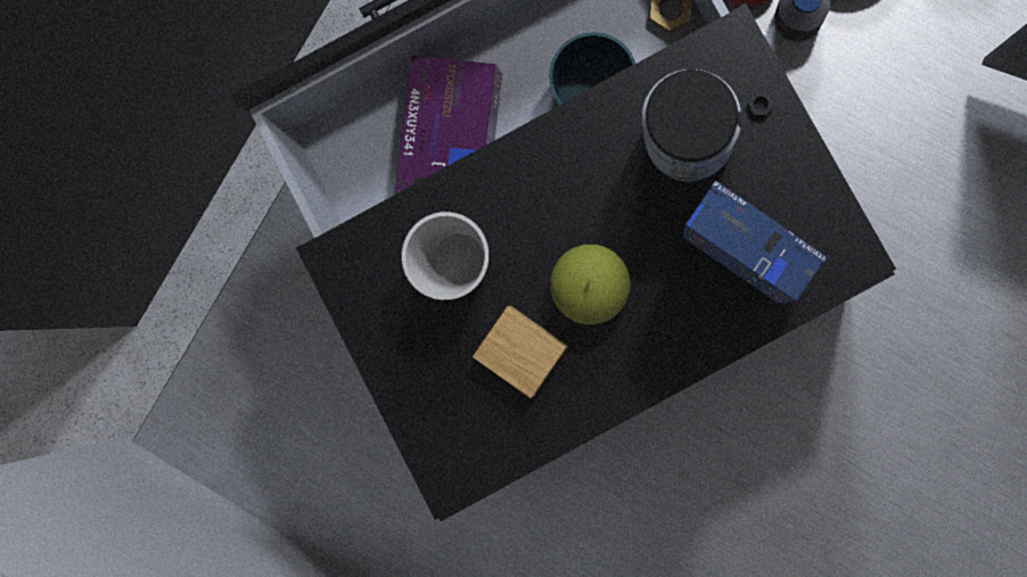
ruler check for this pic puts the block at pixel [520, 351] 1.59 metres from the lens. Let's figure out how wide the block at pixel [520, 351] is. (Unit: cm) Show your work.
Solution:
Distance = 159.0 cm (as stated)
Opposite edges: (491, 331), (549, 371)
Span in pixels = √((549 − 491)² + (371 − 331)²) = 70 px
Focal length ≈ 1490 px
Real span = distance × span in pixels ÷ focal length = 159.0 × 70 ÷ 1490 = 7.5 cm
